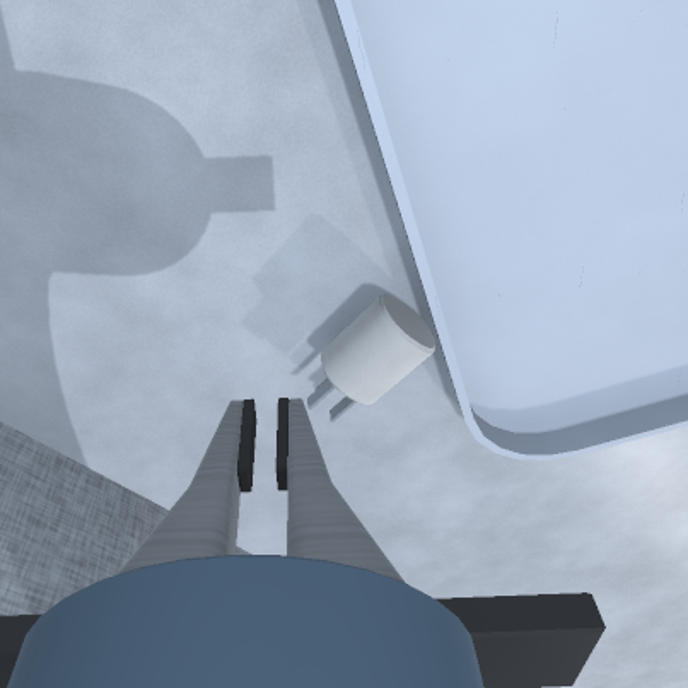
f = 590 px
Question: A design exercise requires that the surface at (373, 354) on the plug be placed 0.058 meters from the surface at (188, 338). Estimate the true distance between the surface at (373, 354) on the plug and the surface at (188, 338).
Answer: Just about 0.08 meters.

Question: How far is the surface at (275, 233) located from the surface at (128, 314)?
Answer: My estimate is 0.072 meters.

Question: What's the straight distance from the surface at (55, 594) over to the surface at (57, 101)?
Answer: approx 0.373 meters

